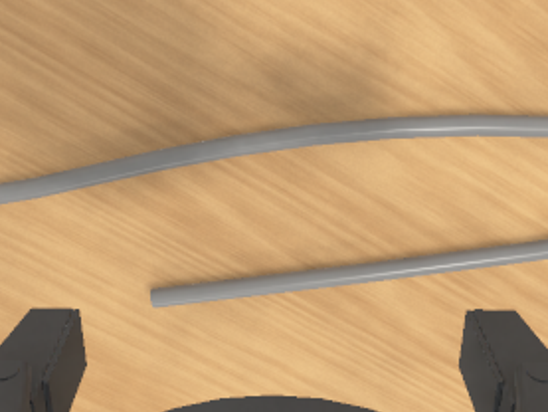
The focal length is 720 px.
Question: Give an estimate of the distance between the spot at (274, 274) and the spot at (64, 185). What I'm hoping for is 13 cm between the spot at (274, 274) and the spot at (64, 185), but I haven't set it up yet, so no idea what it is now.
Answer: 7.2 cm

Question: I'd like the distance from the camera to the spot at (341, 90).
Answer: 21.2 cm

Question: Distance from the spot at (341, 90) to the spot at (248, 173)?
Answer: 3.8 cm

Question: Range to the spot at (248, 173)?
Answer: 22.2 cm

